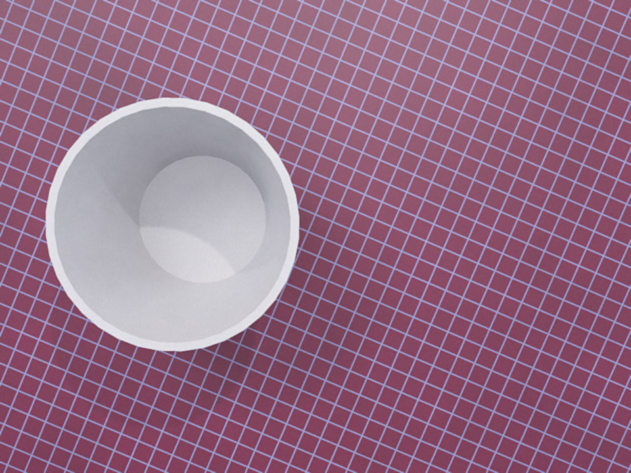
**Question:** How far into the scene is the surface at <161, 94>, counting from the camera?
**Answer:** 354 millimetres.

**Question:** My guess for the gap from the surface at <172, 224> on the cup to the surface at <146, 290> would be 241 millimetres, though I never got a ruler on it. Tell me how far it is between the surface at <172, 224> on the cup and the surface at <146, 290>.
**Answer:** 41 millimetres.

